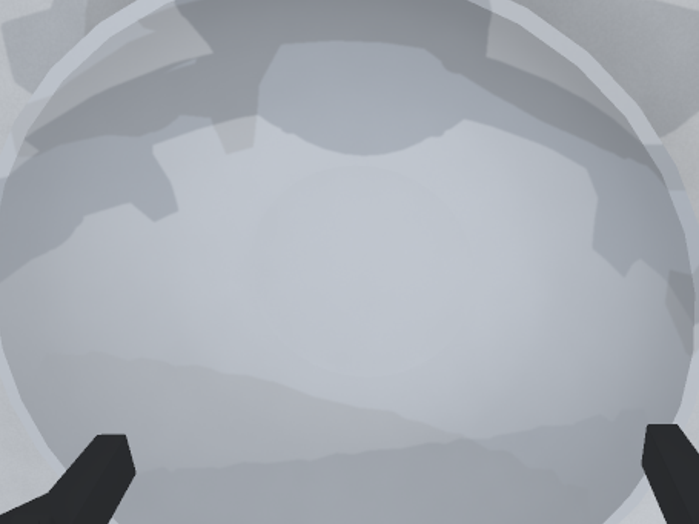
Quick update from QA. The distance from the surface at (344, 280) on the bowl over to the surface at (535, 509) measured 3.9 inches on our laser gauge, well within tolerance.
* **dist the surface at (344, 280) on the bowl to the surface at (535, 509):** 3.9 inches
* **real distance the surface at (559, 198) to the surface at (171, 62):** 4.6 inches
